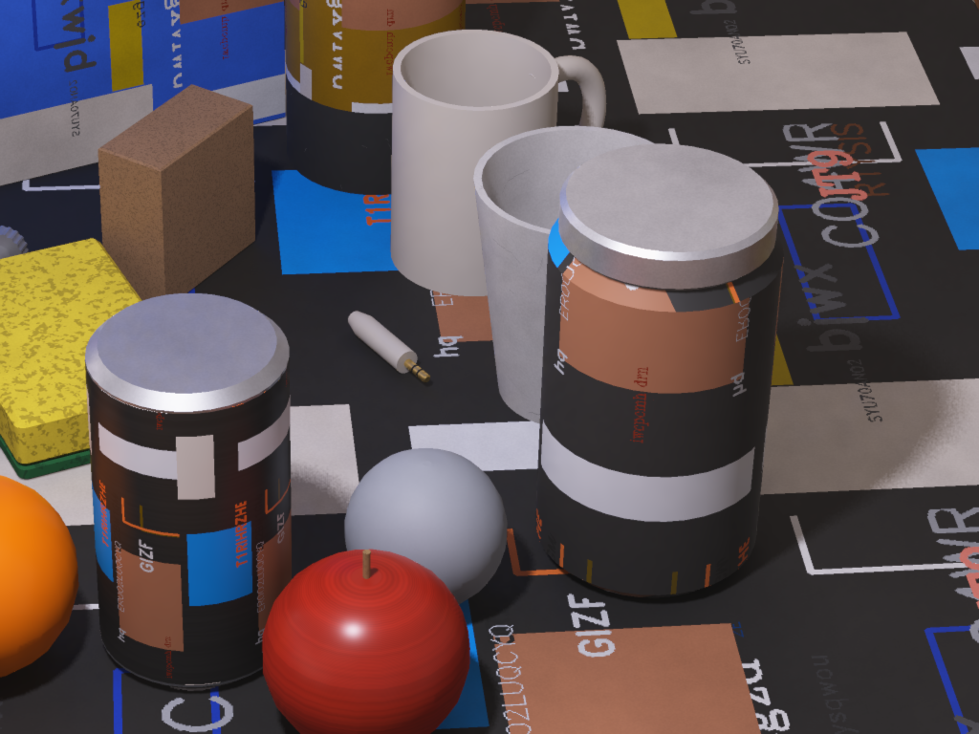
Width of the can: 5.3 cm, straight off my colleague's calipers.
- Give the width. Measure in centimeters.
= 5.3
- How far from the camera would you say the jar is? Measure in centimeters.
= 83.6
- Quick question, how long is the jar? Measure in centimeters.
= 12.9
